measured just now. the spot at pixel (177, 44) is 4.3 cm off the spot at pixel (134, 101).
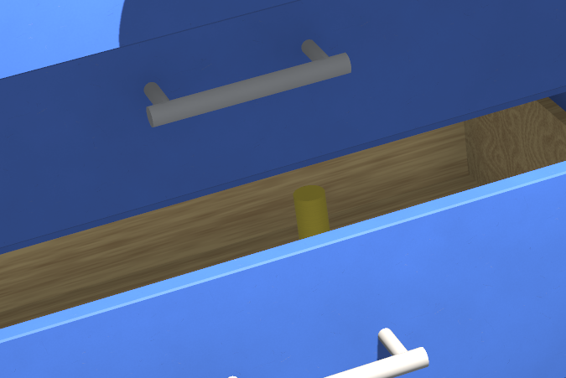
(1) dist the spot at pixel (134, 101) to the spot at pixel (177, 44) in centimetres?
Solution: 4.3
